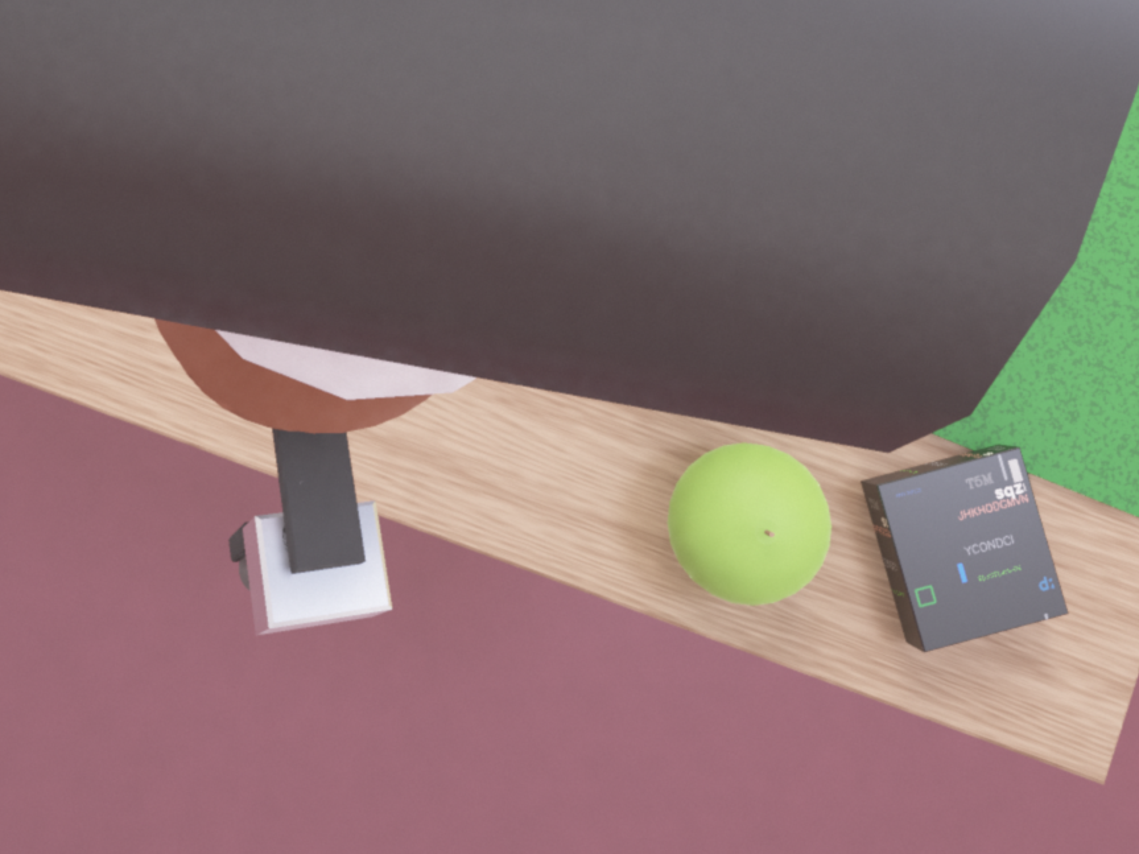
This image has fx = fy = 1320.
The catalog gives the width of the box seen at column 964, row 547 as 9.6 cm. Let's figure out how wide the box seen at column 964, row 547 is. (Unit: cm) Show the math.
Real size: about 9.6 cm (given)
Answer: 9.6 cm
